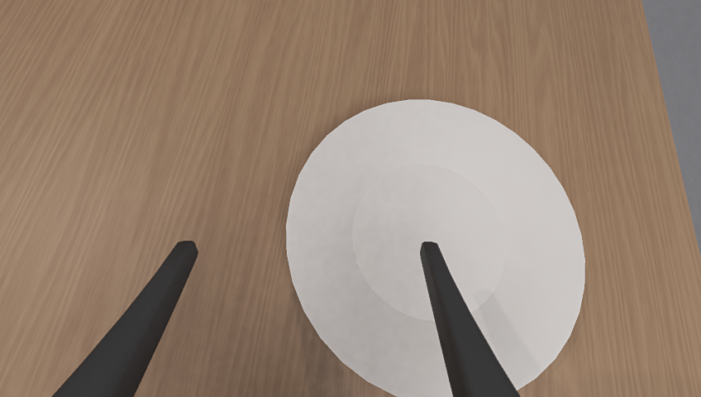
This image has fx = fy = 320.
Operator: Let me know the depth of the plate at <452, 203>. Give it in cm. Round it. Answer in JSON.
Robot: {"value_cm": 19}
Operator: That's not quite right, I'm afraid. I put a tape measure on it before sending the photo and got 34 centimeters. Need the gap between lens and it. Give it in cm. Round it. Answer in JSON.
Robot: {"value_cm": 34}
